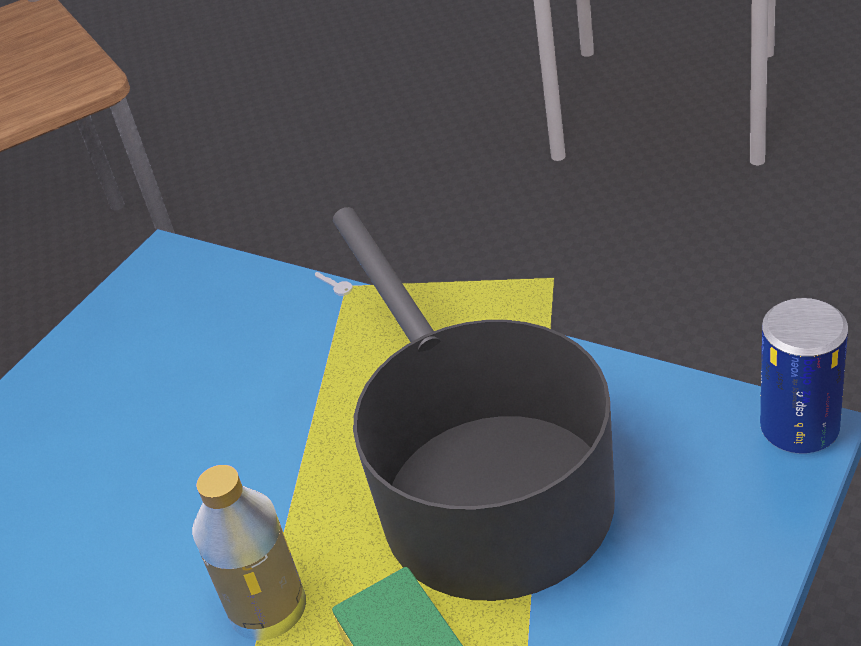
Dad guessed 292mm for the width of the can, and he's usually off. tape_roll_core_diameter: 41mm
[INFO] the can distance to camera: 1005mm
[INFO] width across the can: 63mm
